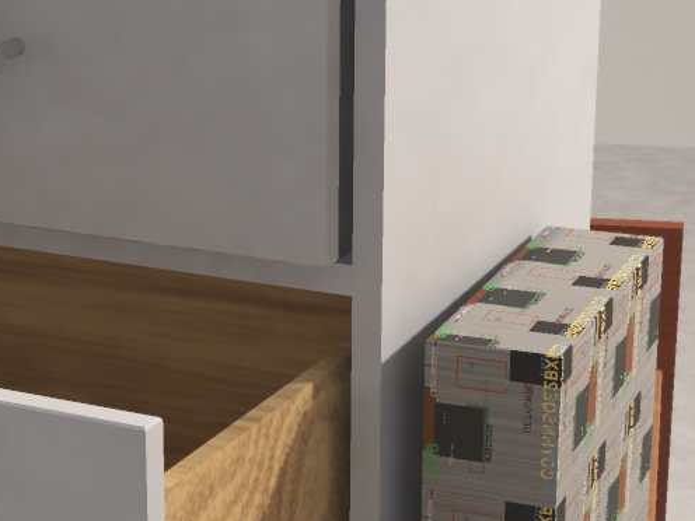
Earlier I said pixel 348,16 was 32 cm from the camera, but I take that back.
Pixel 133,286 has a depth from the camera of 100 cm.
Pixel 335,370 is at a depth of 84 cm.
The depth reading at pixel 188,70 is 81 cm.
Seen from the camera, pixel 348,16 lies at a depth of 80 cm.
